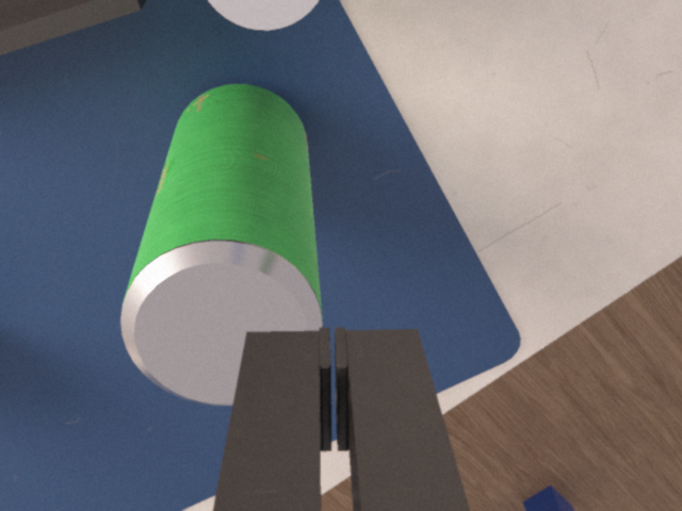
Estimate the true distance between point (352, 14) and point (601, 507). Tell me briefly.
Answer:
Going straight from point (352, 14) to point (601, 507) covers 66.3 in.
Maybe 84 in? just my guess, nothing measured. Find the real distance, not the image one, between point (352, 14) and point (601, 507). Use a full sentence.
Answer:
The vector from point (352, 14) to point (601, 507) has a length of 66.3 in.
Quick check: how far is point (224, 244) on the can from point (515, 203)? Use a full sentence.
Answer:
From point (224, 244) on the can to point (515, 203) it is 7.2 in.
